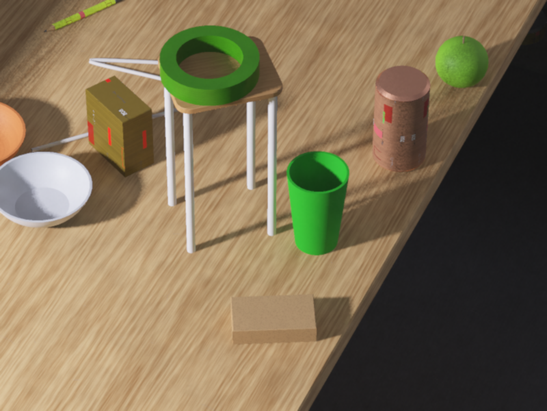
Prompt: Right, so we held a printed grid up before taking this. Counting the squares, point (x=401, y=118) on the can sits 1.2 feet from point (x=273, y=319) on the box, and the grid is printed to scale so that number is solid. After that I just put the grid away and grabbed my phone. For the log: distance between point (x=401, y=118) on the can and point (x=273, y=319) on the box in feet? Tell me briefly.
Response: Based on your figure, 1.2 feet.

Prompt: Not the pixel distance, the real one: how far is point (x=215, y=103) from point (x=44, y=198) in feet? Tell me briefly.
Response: Straight line: 1.2 feet.

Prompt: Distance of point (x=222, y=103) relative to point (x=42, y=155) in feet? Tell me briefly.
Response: 1.2 feet

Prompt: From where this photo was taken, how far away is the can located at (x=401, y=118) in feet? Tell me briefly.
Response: 10.7 feet.

